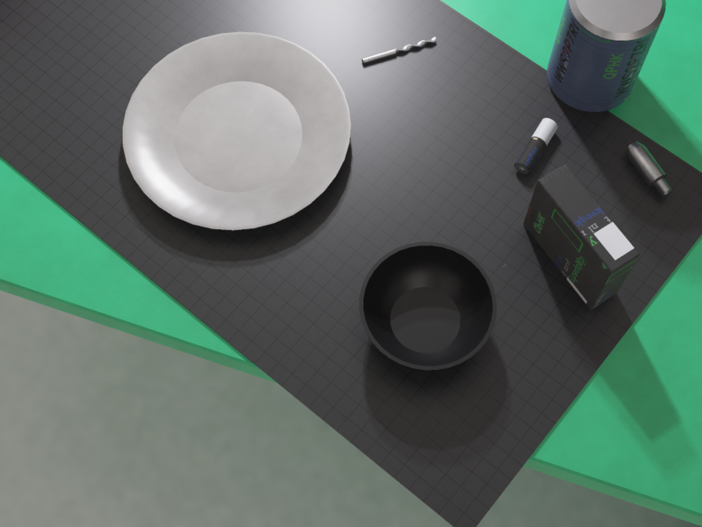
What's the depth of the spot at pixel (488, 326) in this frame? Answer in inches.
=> 31 inches
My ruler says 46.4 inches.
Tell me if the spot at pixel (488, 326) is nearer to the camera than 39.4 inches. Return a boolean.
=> False
